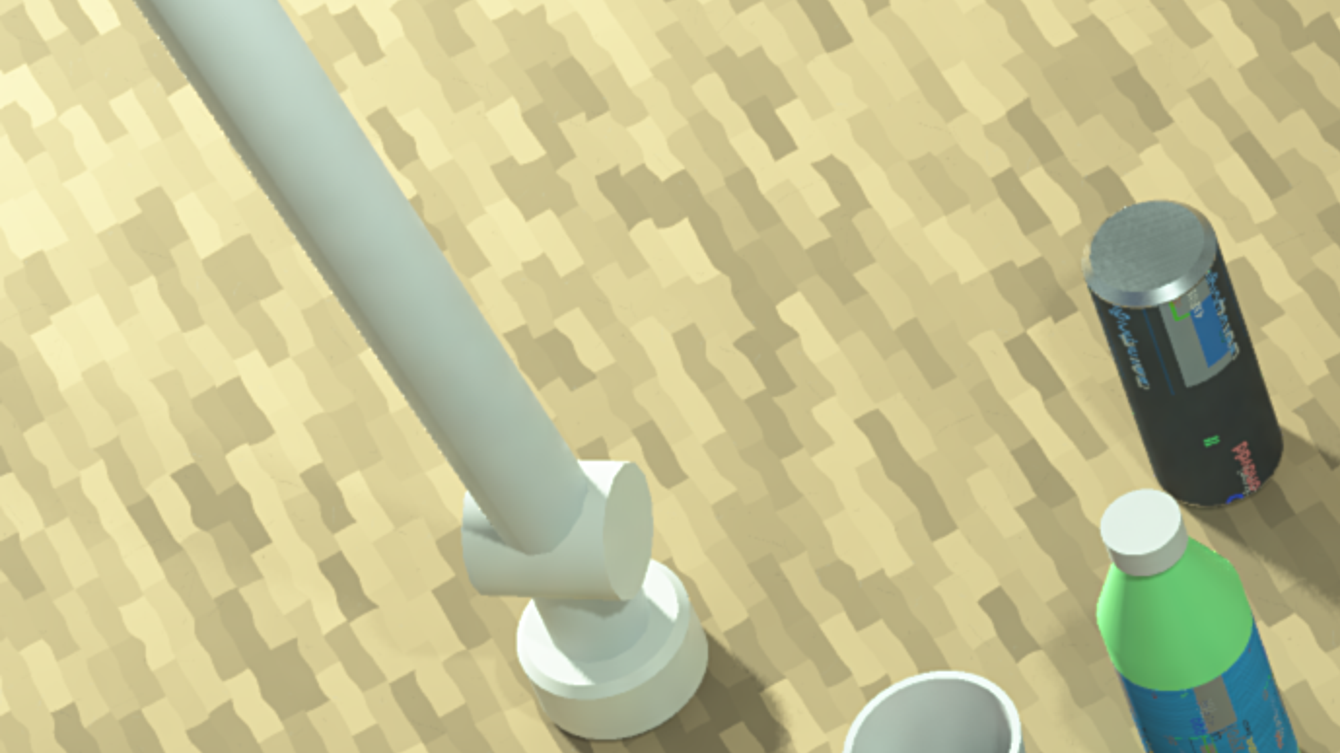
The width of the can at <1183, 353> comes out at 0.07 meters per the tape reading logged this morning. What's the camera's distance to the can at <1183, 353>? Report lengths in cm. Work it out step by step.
Real span = 7.0 cm (your figure)
Edges: (1118, 375), (1248, 331)
Span in pixels = √((1248 − 1118)² + (375 − 331)²) = 137 px
Focal length ≈ 7100 px
Distance = focal length × real span ÷ span in pixels = 7100 × 7.0 ÷ 137 = 362.8 cm
